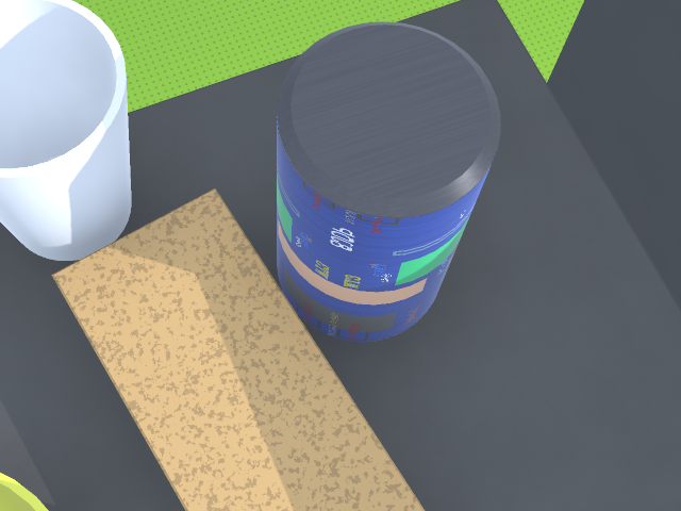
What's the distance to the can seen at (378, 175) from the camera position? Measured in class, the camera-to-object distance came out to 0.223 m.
0.223 m

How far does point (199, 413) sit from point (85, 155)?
0.077 m

